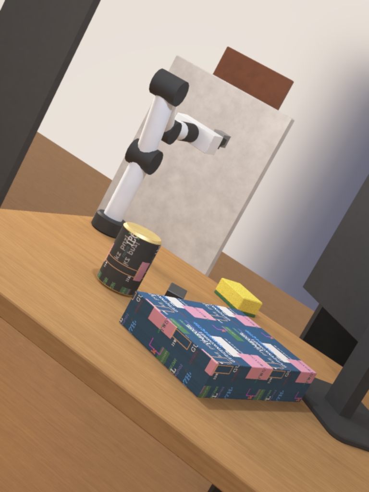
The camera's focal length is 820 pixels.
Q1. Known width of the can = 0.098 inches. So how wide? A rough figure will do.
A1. 0.098 inches can't be right. It looks like about 3 inches.

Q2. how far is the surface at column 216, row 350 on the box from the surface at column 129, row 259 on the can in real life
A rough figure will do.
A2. 10 inches.

